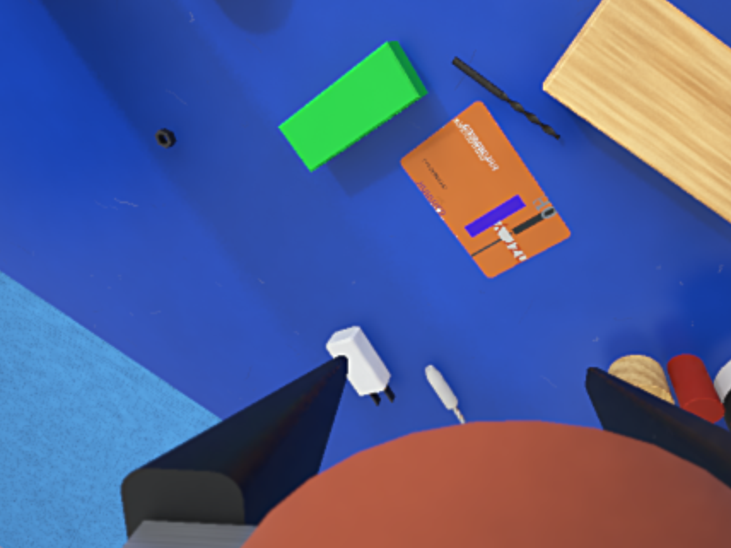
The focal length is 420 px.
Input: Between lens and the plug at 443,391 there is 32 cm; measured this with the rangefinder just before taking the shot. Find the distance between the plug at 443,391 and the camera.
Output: 32 cm.
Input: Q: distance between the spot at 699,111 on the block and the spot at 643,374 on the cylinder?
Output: It comes to 15.8 cm.
